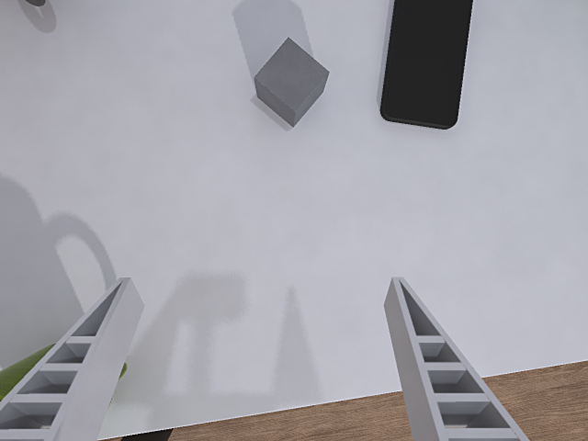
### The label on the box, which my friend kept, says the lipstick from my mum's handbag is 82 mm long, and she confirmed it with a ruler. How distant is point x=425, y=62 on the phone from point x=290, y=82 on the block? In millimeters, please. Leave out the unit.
130

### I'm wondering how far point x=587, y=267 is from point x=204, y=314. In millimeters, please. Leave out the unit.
353

